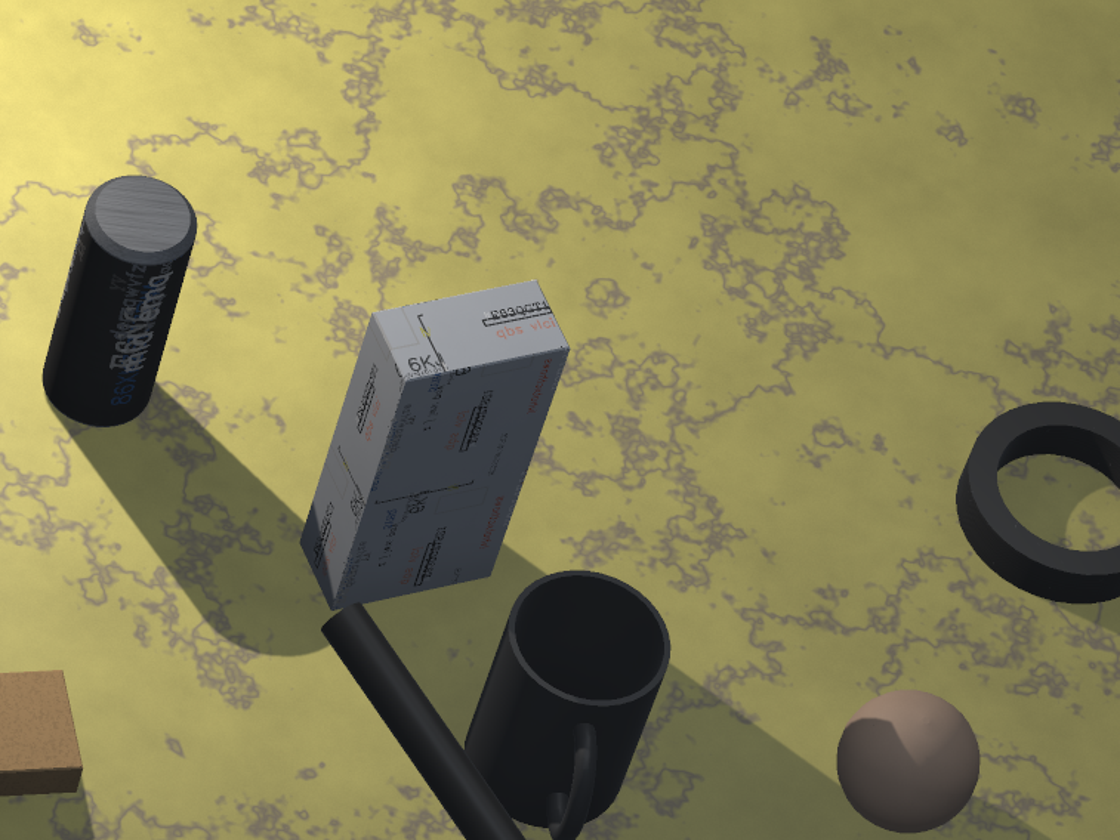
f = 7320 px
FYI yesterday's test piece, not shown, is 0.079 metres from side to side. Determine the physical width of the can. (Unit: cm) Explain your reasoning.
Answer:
Distance from the camera ≈ 342.4 cm
Opposite edges: (66, 286), (171, 316)
Span in the image = sqrt((171 - 66)^2 + (316 - 286)^2) = 109 px
True span = distance from the camera * span in the image / focal length = 342.4 * 109 / 7320 = 5.1 cm
